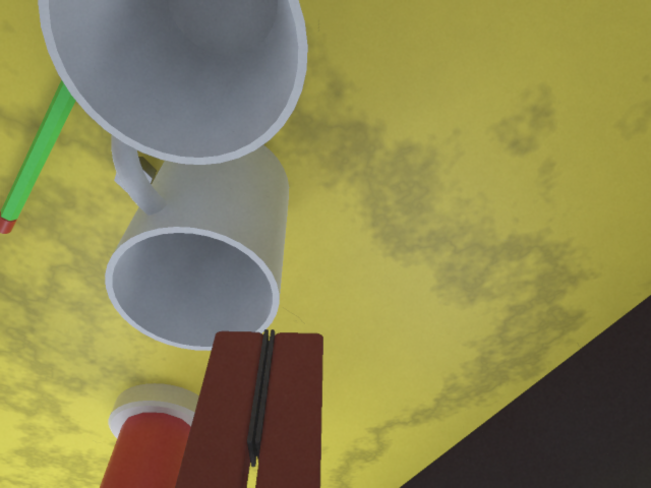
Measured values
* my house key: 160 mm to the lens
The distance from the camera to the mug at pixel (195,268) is 272 mm.
